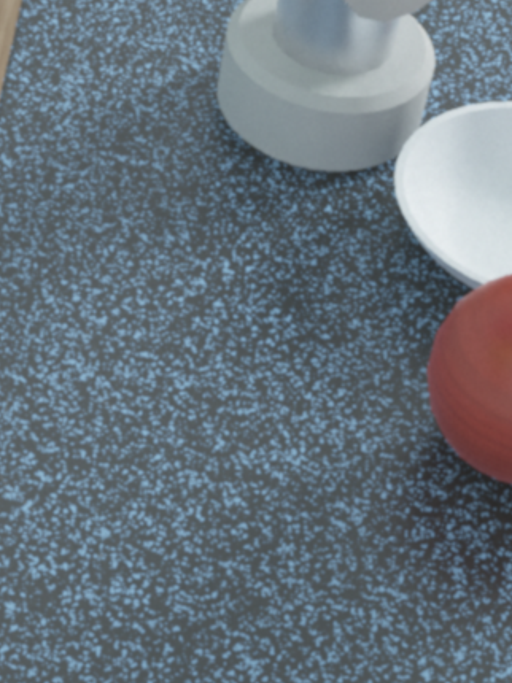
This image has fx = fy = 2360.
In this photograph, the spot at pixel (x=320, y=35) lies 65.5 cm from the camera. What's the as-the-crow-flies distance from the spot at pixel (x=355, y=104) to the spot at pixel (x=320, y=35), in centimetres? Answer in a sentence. The spot at pixel (x=355, y=104) and the spot at pixel (x=320, y=35) are 2.1 cm apart.
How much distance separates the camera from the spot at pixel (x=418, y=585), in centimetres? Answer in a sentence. The range from the camera to the spot at pixel (x=418, y=585) is 57.3 cm.
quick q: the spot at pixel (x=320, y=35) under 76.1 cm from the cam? yes
